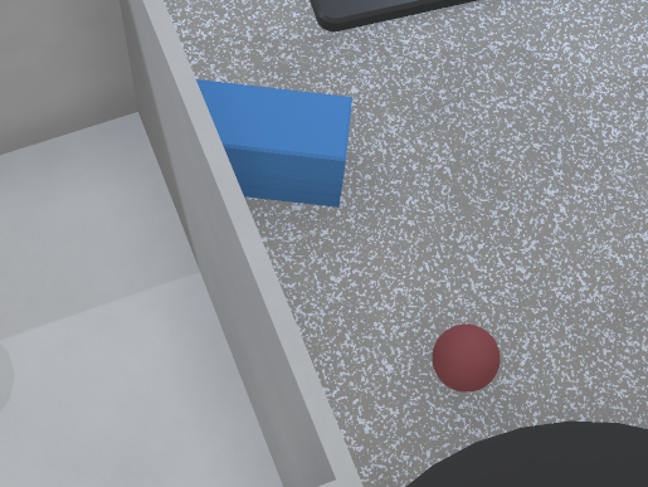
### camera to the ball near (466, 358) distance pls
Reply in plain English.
The ball near (466, 358) sits about 58 centimeters away.

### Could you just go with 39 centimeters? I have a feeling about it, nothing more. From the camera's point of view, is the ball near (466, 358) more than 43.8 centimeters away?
Yep.

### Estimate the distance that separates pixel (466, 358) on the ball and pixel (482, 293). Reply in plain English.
About 5.5 centimeters, straight-line.

